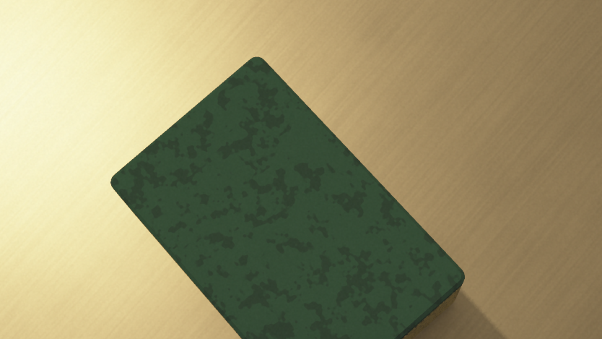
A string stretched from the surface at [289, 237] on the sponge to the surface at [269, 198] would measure 13 millimetres.
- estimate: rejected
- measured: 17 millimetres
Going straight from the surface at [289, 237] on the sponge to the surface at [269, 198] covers 17 millimetres.
